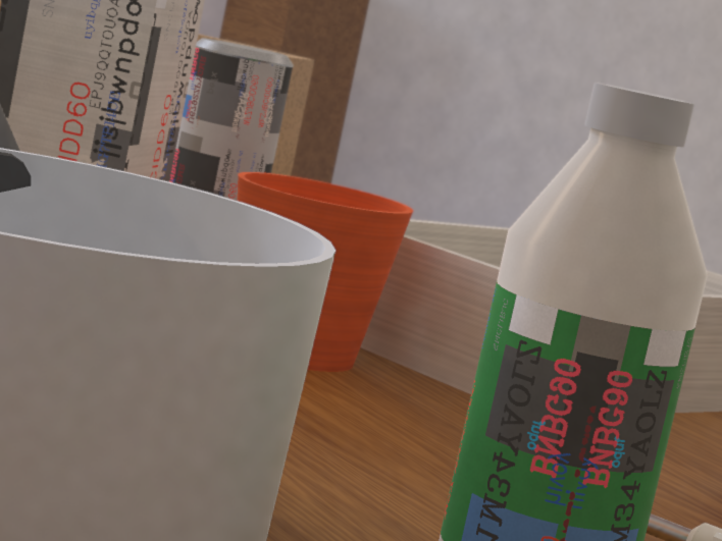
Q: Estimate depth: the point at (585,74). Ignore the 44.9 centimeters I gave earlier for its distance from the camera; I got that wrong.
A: Approx. 371.9 centimeters.
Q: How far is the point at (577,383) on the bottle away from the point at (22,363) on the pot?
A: Approx. 15.7 centimeters.
